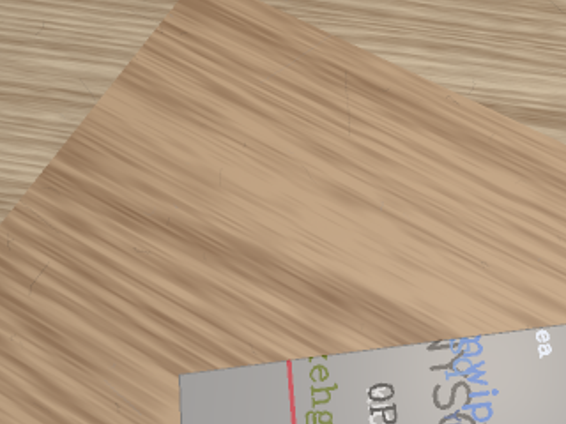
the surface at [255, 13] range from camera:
20.9 inches
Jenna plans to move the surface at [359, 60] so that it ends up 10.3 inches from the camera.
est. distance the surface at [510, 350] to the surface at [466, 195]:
4.6 inches
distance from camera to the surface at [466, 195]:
18.5 inches
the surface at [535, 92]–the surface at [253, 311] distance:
6.5 inches
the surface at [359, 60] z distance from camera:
20 inches
